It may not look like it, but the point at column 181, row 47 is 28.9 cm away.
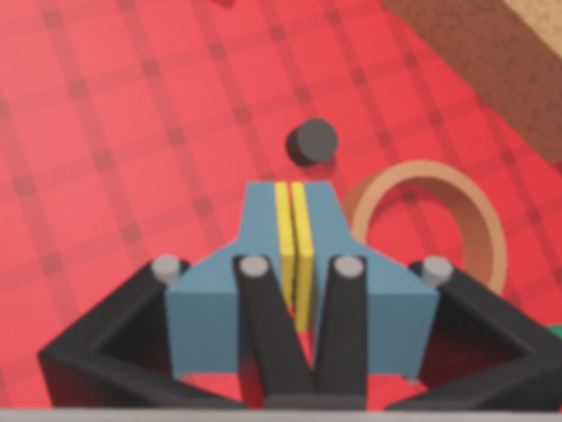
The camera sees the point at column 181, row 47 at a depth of 28.9 cm.
